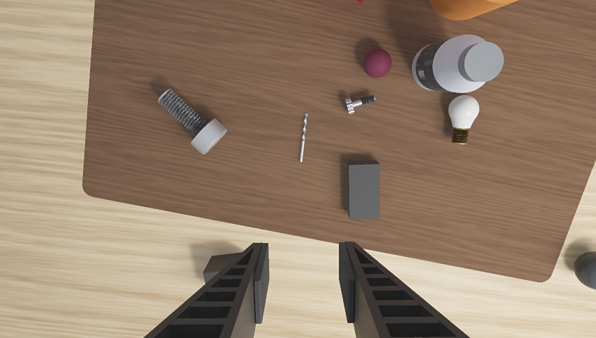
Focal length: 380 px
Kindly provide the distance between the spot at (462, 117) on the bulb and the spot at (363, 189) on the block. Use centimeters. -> 12.6 centimetres
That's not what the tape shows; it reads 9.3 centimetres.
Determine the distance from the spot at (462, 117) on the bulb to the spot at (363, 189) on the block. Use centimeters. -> 9.3 centimetres
